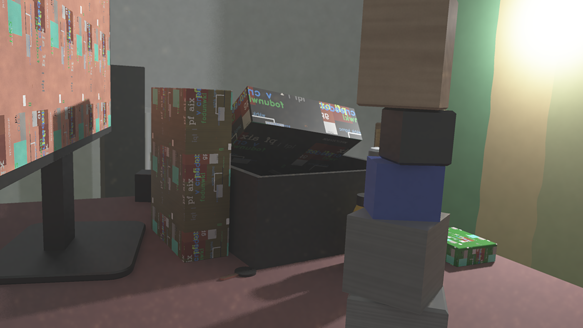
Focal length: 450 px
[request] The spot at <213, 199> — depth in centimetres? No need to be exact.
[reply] 60
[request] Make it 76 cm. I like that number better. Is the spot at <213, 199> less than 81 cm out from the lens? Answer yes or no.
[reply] yes
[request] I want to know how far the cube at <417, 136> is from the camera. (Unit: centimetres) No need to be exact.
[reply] 21
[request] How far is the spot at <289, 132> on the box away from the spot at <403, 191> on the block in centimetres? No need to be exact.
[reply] 47
